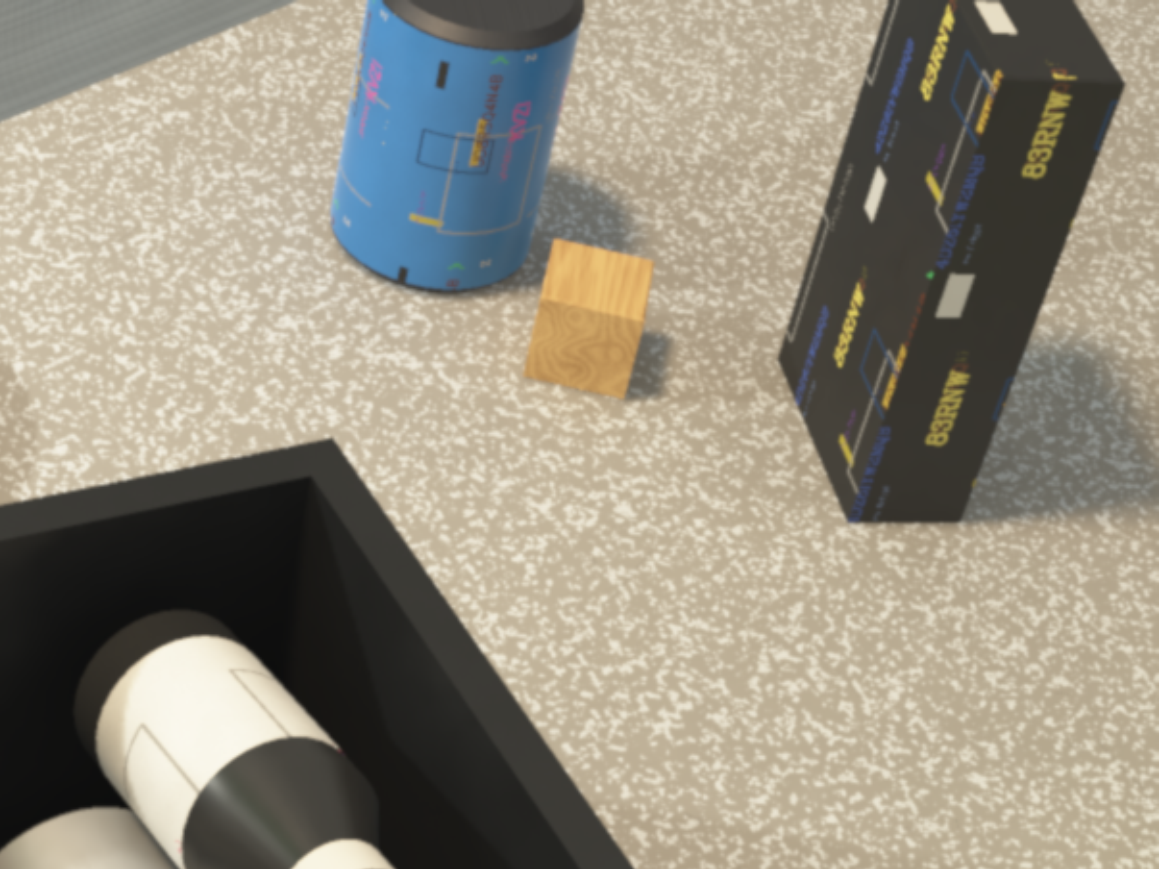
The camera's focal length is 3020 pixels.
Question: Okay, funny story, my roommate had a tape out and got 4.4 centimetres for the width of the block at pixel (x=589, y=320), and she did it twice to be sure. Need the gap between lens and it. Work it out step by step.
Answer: Actual span = 4.4 cm, as given
Opposite edges: (539, 307), (640, 330)
Span in pixels = sqrt((640 - 539)^2 + (330 - 307)^2) = 104 px
Distance from the camera = focal length * actual span / span in pixels = 3020 * 4.4 / 104 = 127.8 cm
